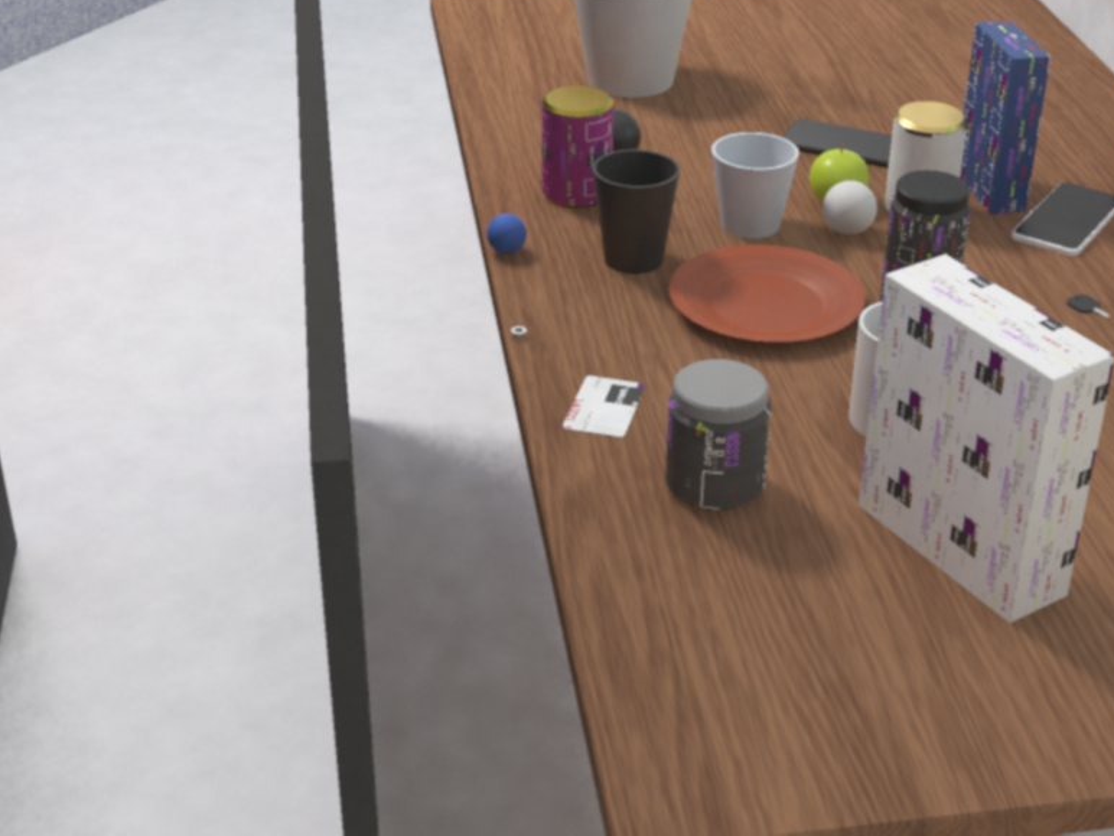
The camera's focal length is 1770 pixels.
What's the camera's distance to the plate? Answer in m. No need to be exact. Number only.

1.7

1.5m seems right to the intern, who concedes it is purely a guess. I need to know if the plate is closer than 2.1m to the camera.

yes

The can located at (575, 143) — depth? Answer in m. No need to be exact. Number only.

1.8

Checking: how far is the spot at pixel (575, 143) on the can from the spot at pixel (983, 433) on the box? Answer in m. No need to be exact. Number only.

0.7

